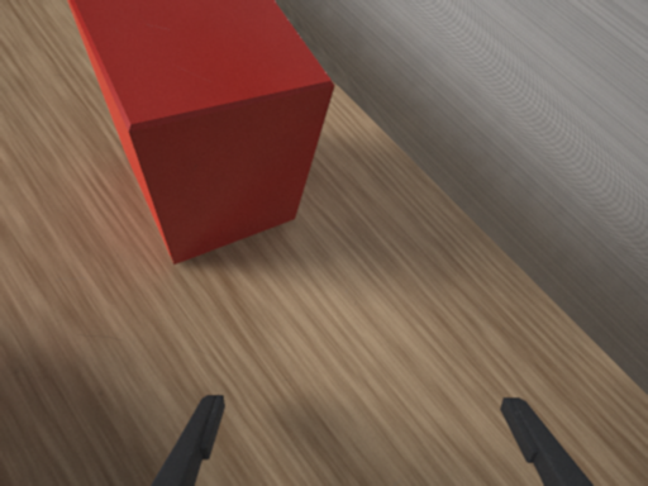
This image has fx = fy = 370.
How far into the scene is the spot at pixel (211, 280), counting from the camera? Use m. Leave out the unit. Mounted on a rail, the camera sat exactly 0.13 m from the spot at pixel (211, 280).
0.13
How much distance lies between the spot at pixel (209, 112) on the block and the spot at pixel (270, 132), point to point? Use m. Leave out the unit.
0.019
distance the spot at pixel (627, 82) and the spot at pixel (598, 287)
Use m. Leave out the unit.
0.218
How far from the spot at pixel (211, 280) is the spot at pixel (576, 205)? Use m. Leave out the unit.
0.395
